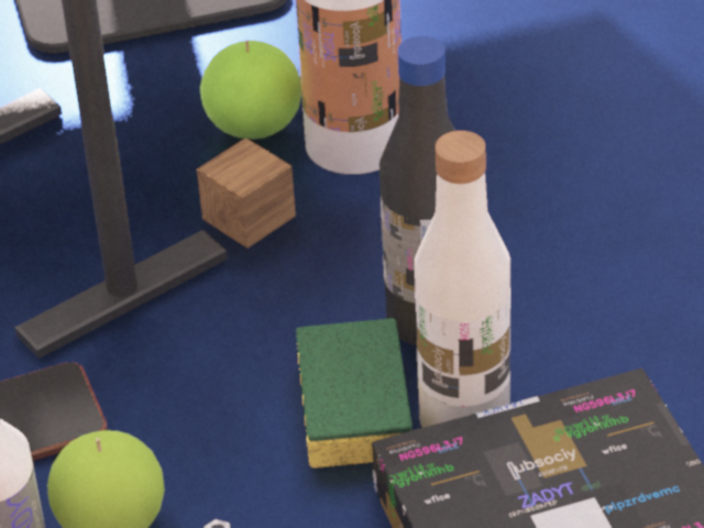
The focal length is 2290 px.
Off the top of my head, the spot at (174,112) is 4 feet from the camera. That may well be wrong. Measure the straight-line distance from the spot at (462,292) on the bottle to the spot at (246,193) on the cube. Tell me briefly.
That's roughly 1 foot.

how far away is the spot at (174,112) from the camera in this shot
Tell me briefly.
About 6 feet.

